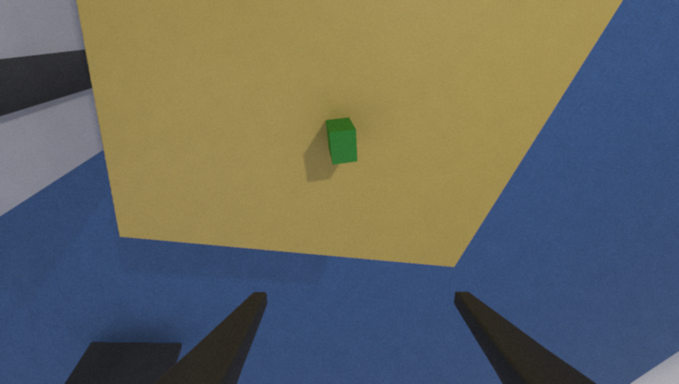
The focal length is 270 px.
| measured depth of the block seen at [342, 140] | 36.4 cm. |
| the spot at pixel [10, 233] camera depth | 120.9 cm. |
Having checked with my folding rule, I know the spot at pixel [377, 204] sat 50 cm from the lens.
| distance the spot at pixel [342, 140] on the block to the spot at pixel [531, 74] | 31 cm. |
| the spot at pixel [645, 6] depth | 107.9 cm. |
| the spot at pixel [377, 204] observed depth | 50 cm. |
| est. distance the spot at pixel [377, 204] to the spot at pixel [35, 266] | 179.5 cm. |
